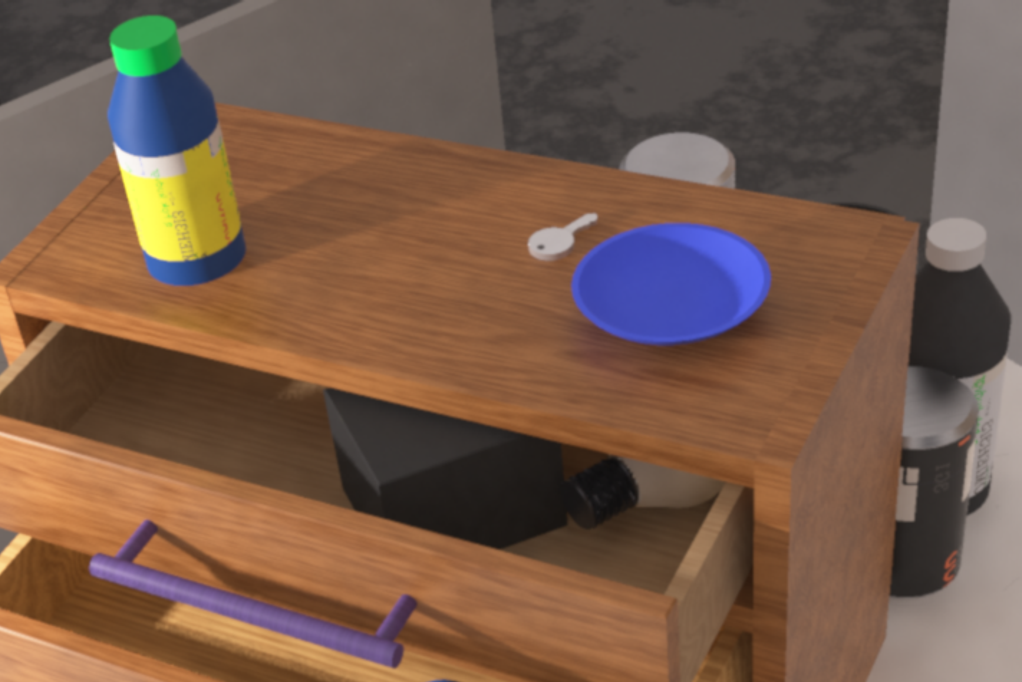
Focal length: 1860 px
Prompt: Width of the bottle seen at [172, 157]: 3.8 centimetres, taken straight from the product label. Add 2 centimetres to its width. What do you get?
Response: 5.8 centimetres.

